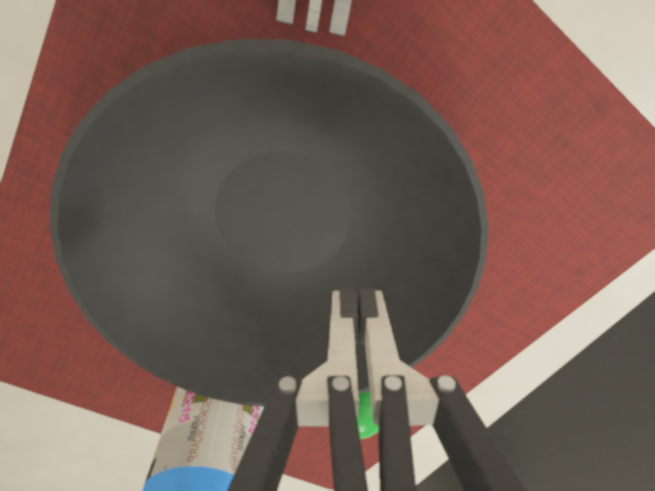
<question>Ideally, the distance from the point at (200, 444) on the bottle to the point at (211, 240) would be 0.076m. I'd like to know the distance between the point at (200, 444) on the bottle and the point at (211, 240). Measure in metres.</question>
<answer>0.105</answer>
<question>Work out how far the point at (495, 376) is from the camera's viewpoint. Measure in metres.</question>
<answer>0.303</answer>
